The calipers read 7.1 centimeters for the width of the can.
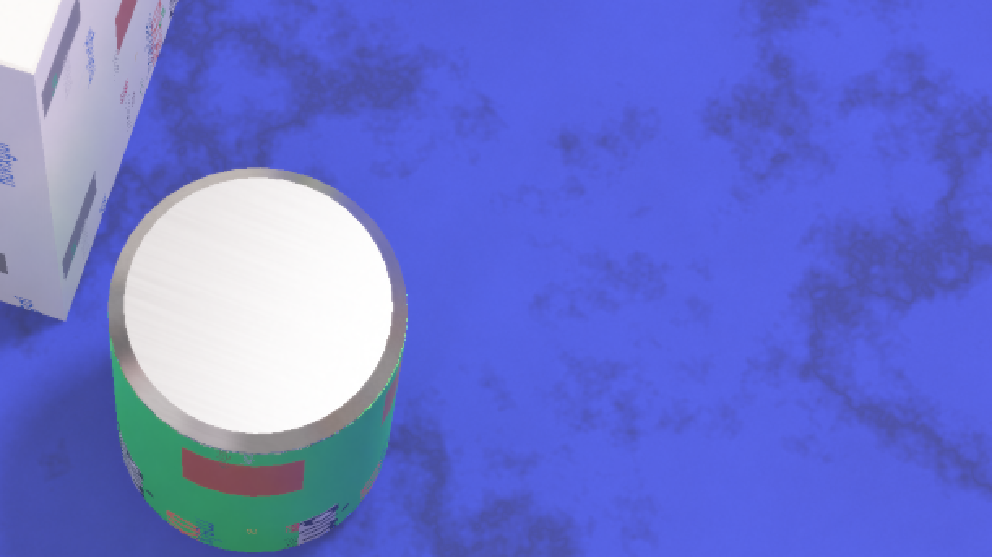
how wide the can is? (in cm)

7.1

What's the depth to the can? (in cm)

92.7

